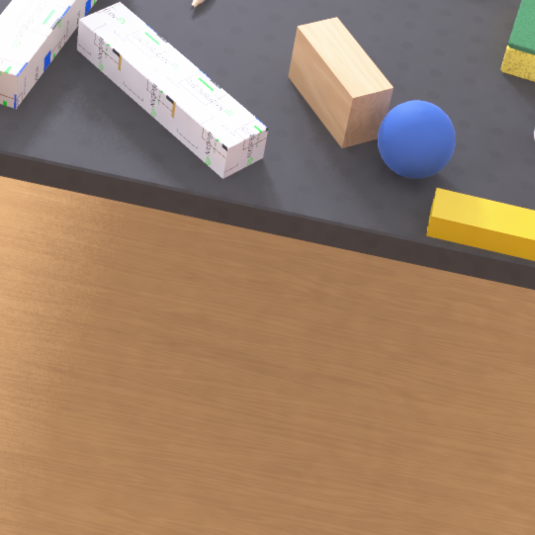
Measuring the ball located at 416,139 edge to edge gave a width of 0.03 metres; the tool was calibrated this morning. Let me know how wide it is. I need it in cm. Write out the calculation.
True span ≈ 3.0 cm (given)
Answer: 3.0 cm
